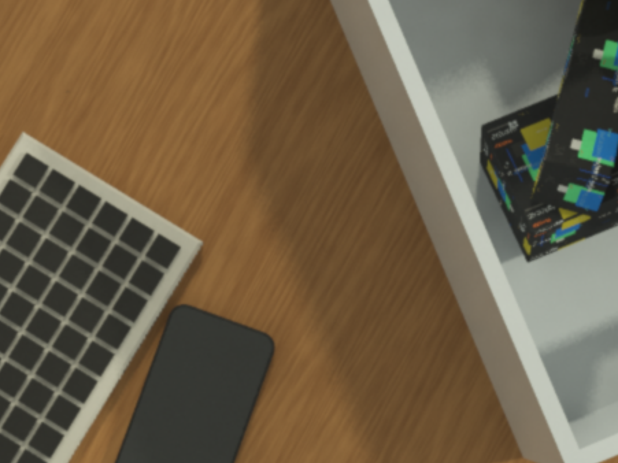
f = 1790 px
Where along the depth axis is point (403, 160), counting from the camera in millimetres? 1085 mm
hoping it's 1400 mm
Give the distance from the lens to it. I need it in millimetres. 1085 mm
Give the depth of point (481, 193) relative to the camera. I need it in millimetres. 1109 mm
